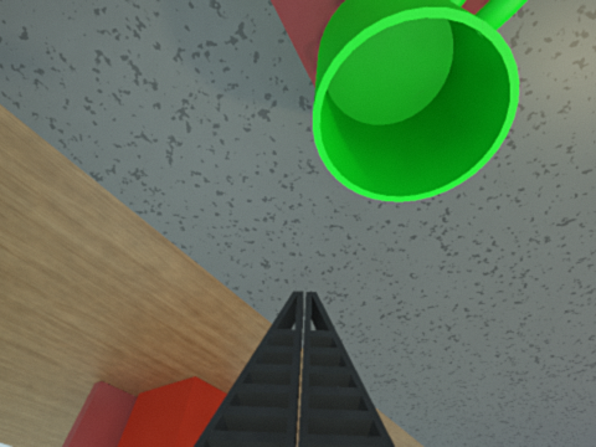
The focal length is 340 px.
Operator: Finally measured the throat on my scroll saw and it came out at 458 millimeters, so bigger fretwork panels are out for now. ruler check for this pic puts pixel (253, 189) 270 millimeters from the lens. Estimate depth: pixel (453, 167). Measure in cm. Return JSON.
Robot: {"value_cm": 16}
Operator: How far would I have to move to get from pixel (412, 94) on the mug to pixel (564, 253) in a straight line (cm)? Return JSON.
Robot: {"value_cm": 21.4}
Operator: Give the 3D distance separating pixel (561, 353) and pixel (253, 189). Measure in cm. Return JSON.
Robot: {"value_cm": 42}
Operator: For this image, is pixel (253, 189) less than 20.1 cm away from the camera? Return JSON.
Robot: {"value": false}
